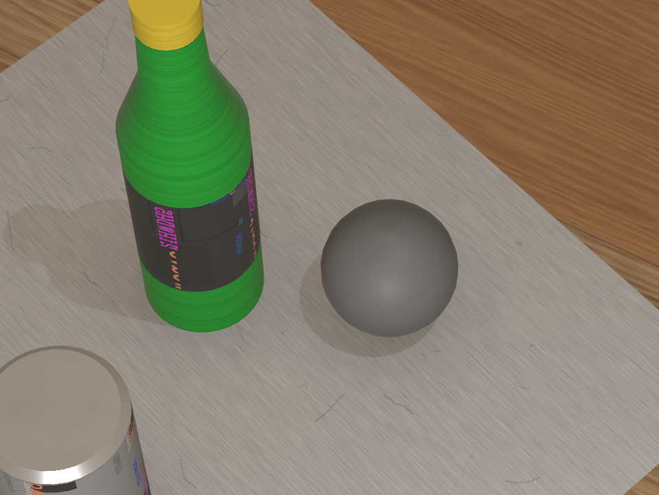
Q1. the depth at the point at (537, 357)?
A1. 110 centimetres

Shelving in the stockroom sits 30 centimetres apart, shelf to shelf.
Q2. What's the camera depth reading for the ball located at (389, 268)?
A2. 106 centimetres

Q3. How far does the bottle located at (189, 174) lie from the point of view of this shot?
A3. 100 centimetres

